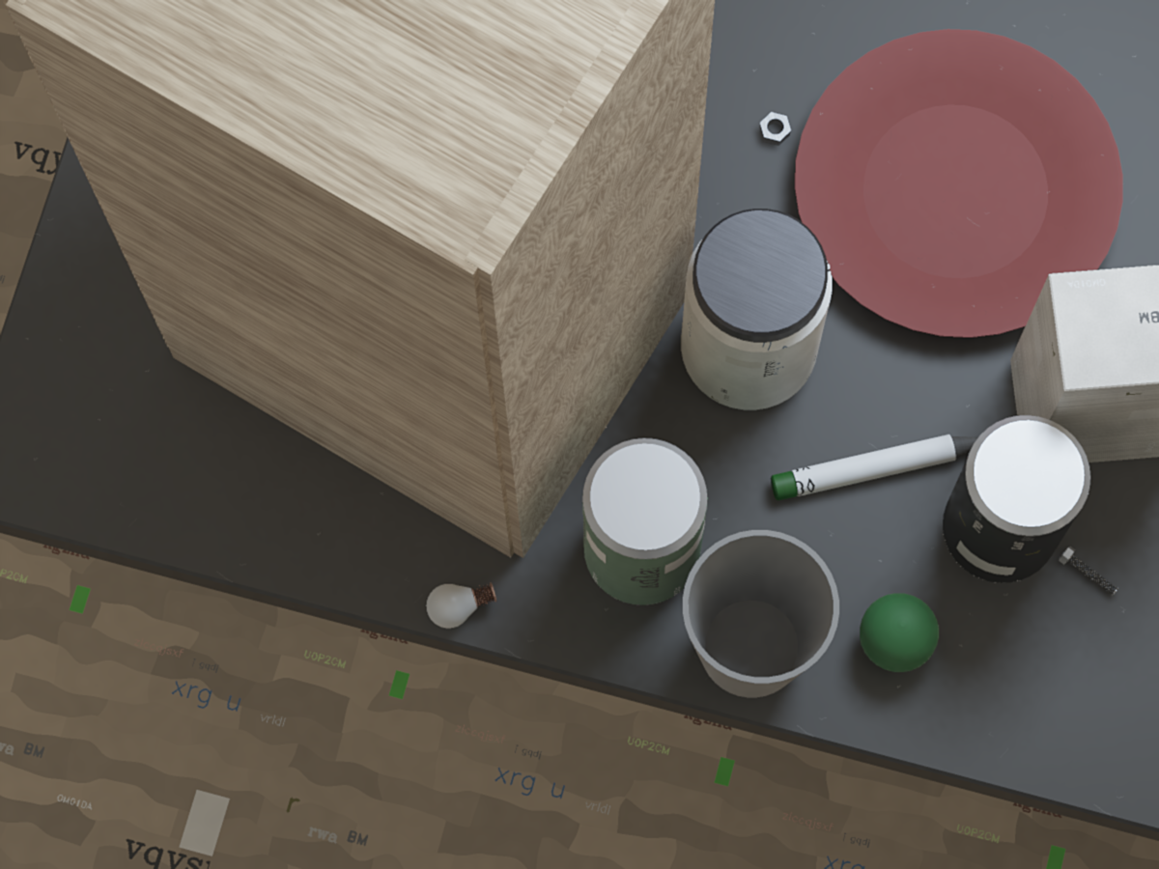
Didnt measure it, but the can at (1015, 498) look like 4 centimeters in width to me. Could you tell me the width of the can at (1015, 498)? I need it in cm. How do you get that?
Depth ≈ 157.2 cm
Edge pixels: (961, 472), (1069, 526)
Size in the image = √((1069 − 961)² + (526 − 472)²) = 121 px
Focal length ≈ 2970 px
Physical size = depth × size in the image / focal length = 157.2 × 121 / 2970 = 6.4 cm
